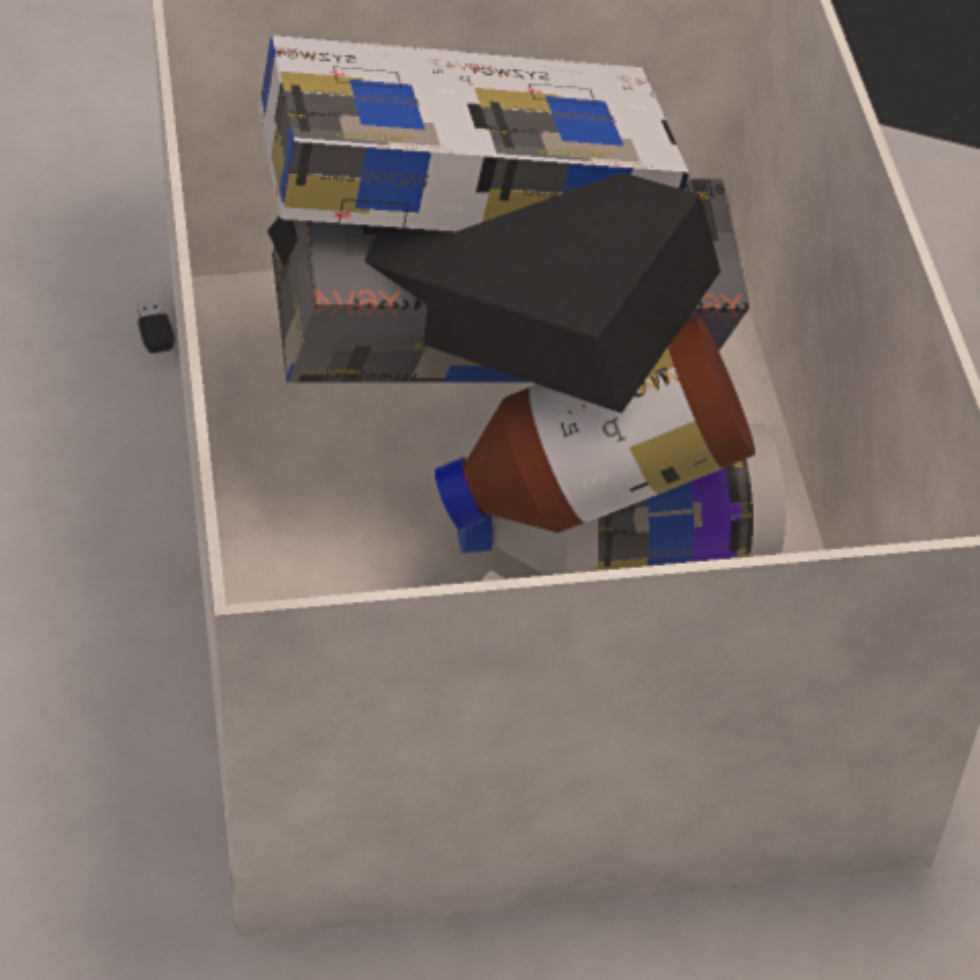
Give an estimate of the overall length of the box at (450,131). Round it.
Around 18 centimetres long.

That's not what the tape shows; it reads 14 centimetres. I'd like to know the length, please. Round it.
14 centimetres.

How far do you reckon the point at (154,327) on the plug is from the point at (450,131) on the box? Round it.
Straight line: 21 centimetres.

